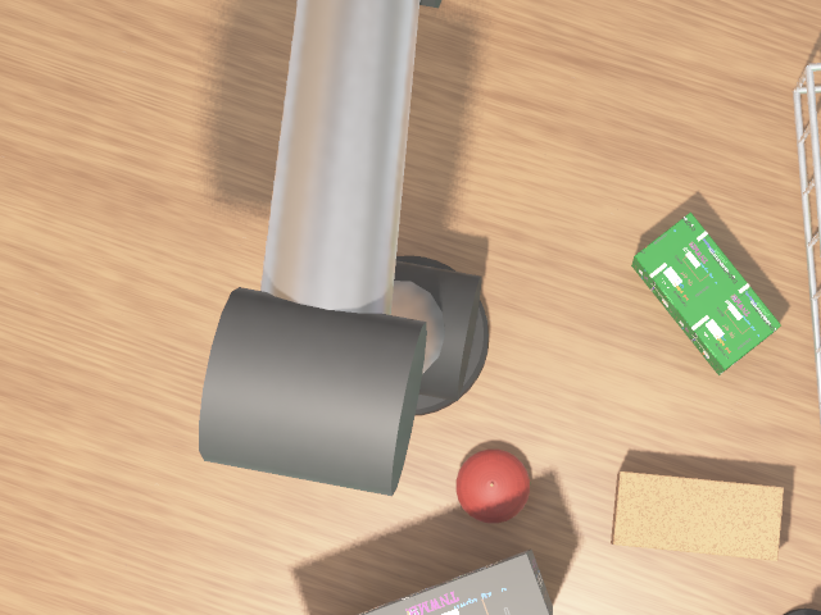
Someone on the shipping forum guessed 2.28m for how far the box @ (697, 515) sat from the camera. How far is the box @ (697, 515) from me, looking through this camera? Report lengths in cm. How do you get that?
Actual span ≈ 6.1 cm
Opposite edges: (694, 551), (701, 479)
Span in pixels = √((701 − 694)² + (551 − 479)²) = 72 px
Focal length ≈ 2050 px
Depth = focal length × actual span ÷ span in pixels = 2050 × 6.1 ÷ 72 = 173.7 cm
